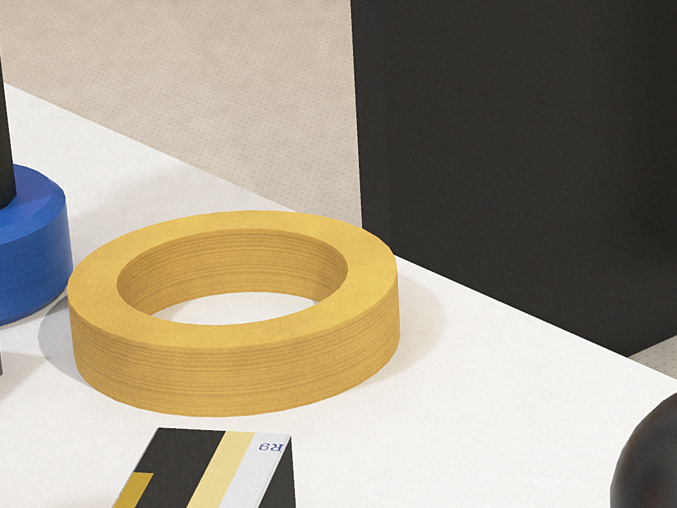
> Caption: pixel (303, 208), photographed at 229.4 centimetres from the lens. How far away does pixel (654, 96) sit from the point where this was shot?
187 centimetres
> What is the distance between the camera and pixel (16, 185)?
57.9 centimetres
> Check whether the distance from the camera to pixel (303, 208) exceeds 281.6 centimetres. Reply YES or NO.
NO
